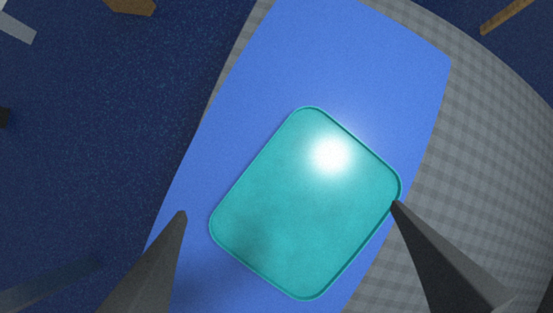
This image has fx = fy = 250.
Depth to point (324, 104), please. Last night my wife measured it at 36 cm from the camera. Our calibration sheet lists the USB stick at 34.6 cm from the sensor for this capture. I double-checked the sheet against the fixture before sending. 36 cm.
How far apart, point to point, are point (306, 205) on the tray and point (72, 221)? 174.6 cm.
